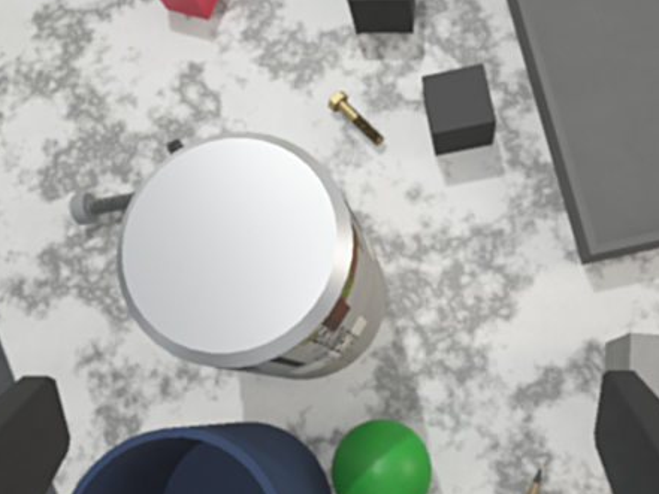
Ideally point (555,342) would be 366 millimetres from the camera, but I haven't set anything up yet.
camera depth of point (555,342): 282 millimetres.
